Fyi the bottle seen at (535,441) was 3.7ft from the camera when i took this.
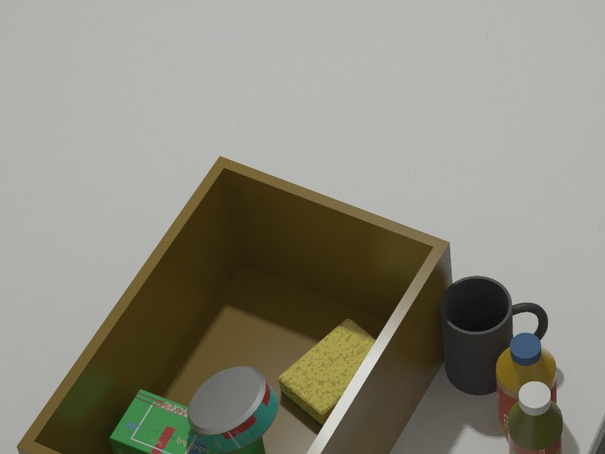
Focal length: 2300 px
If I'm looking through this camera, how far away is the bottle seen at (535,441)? I'll go with the given 3.7ft.
